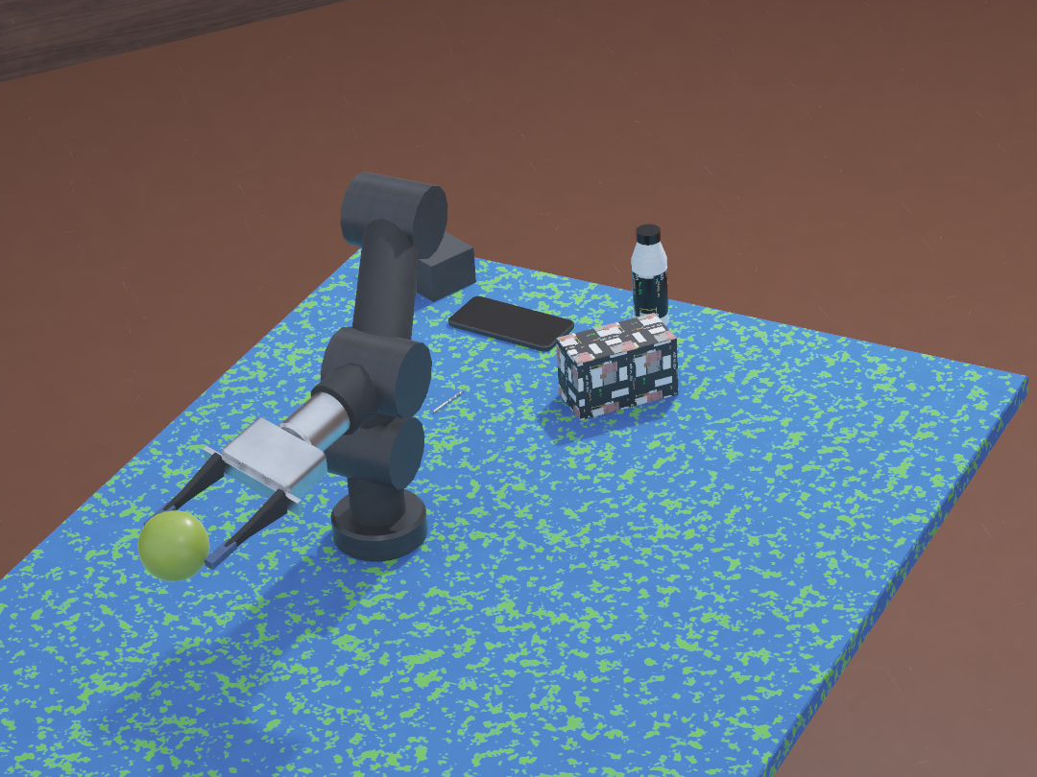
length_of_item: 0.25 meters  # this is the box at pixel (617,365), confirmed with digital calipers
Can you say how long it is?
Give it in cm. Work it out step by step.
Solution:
True size = 25.0 cm (as stated)
Answer: 25.0 cm
